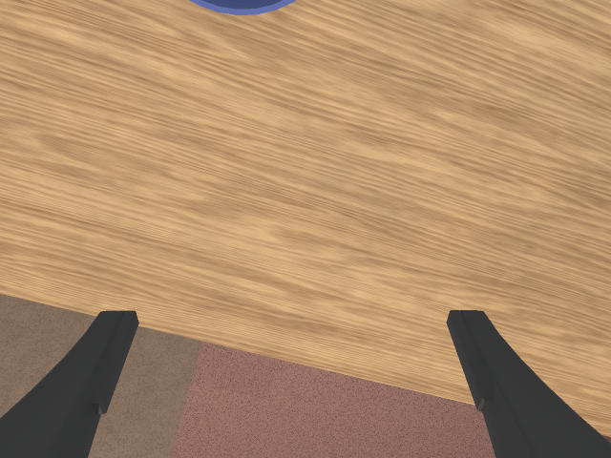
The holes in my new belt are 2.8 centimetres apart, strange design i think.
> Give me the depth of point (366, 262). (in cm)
It's about 39.4 centimeters away.
